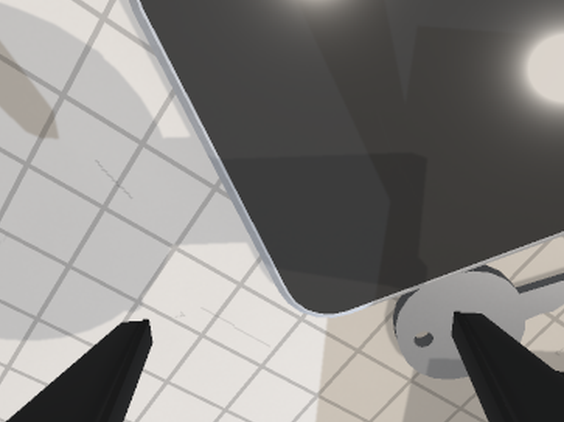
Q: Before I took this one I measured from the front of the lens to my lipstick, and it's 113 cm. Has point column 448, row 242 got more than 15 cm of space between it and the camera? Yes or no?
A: no
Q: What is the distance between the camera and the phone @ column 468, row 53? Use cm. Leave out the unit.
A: 9
